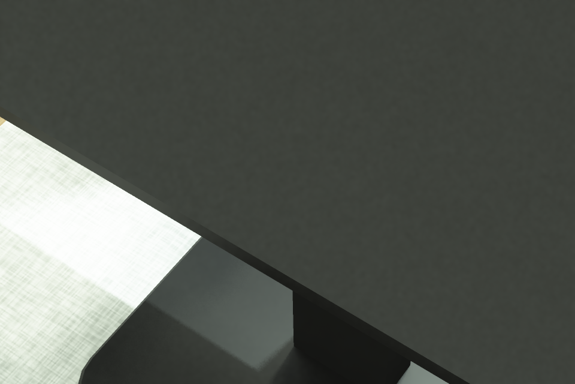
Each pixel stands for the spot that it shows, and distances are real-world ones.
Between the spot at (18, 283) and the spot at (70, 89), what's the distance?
approximately 151 mm
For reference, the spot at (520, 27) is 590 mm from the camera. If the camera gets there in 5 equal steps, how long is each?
118 mm
